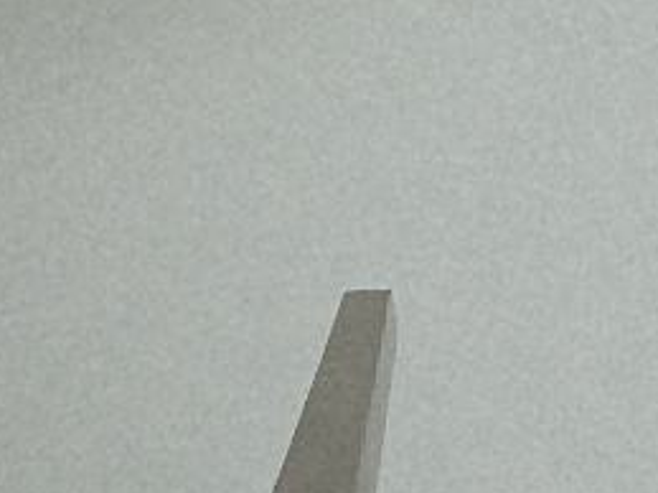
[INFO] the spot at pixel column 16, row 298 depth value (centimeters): 25
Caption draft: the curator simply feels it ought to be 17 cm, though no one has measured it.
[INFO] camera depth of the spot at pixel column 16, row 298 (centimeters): 25
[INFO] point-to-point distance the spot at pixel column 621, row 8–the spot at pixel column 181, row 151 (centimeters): 10
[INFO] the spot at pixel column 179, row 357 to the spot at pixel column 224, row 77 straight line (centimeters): 9
